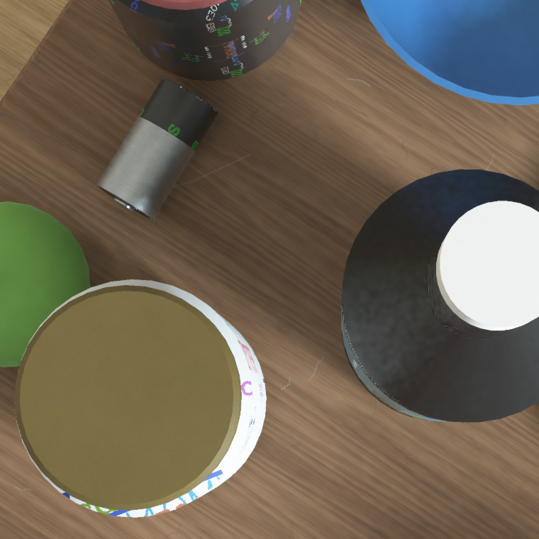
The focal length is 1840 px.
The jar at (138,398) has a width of 8 centimeters.
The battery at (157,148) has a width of 2.5 centimeters.
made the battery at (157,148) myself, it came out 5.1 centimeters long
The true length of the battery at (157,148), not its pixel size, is 5.1 centimeters.
